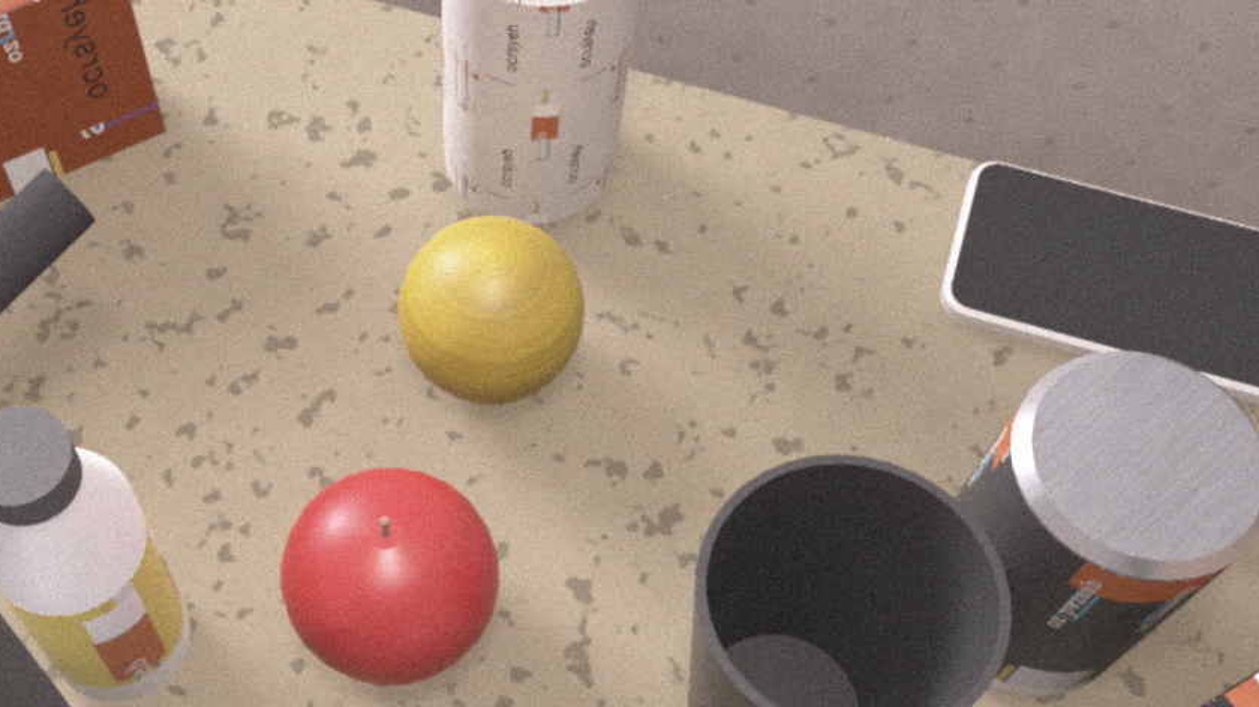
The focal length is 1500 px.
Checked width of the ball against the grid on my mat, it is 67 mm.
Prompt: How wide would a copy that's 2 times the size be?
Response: 134 mm

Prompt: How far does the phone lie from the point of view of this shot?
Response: about 597 mm

